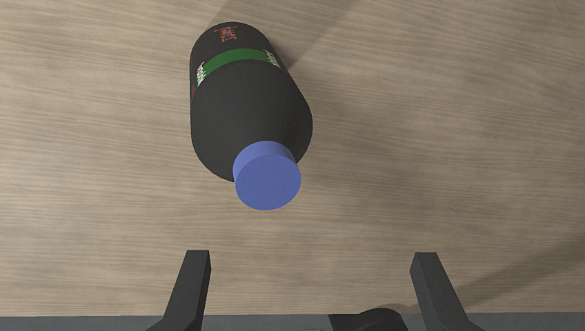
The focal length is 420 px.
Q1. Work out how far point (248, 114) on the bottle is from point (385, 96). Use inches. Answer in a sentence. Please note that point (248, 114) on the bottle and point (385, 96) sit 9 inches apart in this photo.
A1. The Euclidean distance from point (248, 114) on the bottle to point (385, 96) measures 9 inches.

